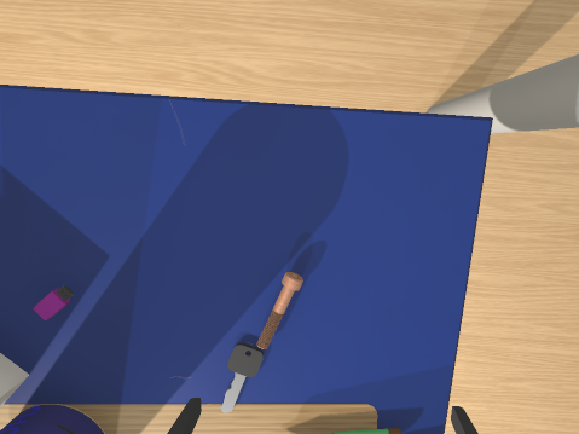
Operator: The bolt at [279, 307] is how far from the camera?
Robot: 0.254 meters
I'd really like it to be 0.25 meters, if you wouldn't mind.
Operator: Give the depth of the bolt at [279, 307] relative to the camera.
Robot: 0.254 meters
